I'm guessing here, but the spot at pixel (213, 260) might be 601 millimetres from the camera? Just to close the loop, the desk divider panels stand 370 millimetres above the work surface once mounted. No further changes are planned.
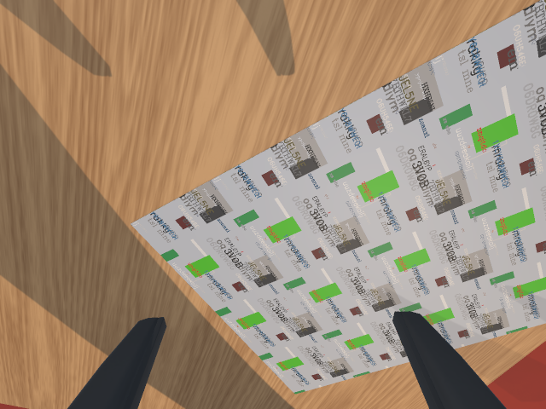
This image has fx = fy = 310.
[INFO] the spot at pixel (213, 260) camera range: 199 millimetres
